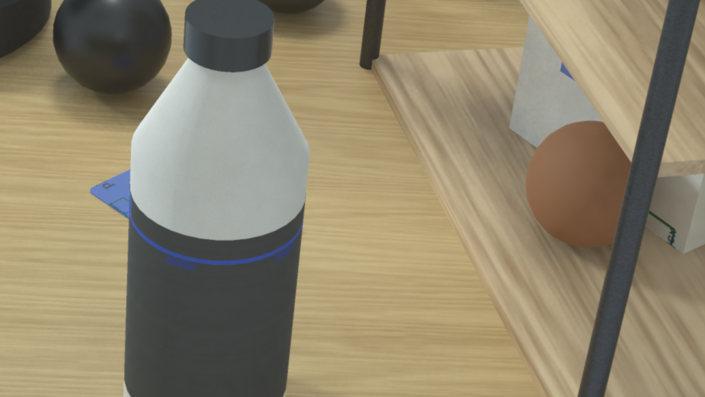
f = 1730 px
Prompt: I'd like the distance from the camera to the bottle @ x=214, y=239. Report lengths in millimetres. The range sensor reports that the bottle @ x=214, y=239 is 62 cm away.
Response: 620

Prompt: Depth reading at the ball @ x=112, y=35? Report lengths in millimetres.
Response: 856

